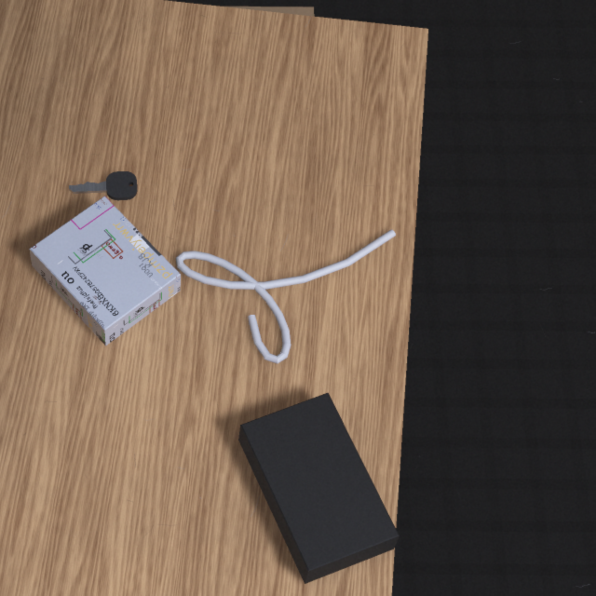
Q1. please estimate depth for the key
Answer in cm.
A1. About 117 centimeters

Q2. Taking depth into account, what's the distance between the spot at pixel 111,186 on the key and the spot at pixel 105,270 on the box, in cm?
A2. About 9 centimeters

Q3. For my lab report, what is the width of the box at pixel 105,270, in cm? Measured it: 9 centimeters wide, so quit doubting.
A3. 9 centimeters

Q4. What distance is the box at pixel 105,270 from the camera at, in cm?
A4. About 111 centimeters

